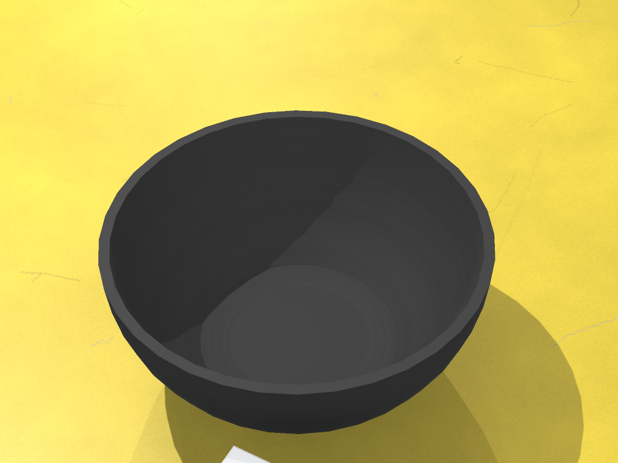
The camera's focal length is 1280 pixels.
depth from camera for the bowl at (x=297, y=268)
0.398 metres
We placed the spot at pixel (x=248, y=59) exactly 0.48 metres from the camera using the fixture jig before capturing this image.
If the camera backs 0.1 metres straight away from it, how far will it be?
0.58 metres
